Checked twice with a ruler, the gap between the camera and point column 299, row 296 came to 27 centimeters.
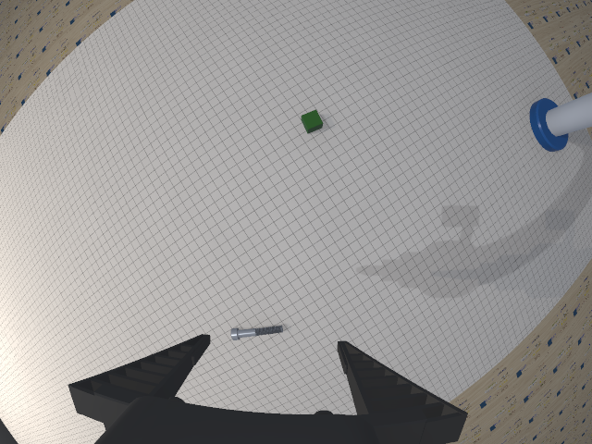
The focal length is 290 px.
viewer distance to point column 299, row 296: 27 centimeters
